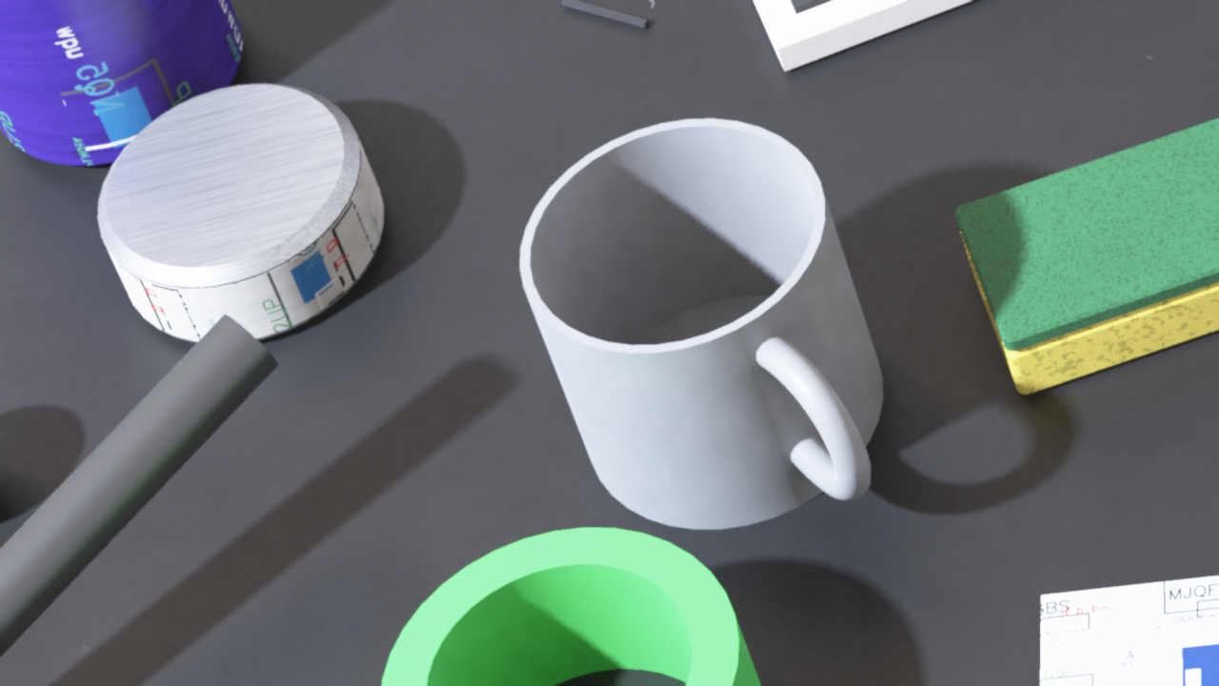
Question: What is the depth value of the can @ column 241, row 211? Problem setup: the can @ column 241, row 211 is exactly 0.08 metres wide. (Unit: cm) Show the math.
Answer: Actual span = 8.0 cm, as given
Opposite edges: (118, 270), (365, 156)
Apparent span = √((365 − 118)² + (270 − 156)²) = 272 px
Focal length ≈ 5470 px
Distance = focal length × actual span ÷ apparent span = 5470 × 8.0 ÷ 272 = 160.9 cm
